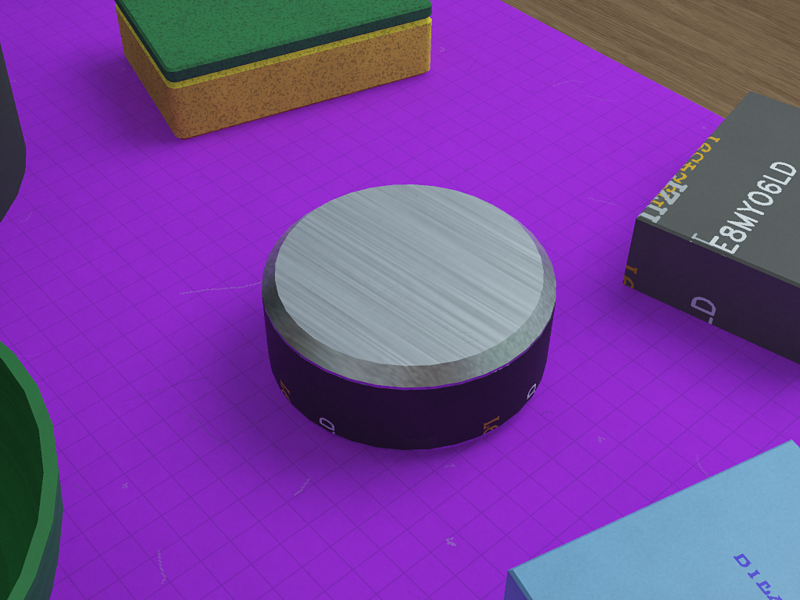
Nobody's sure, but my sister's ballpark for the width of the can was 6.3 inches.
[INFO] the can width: 3.2 inches.
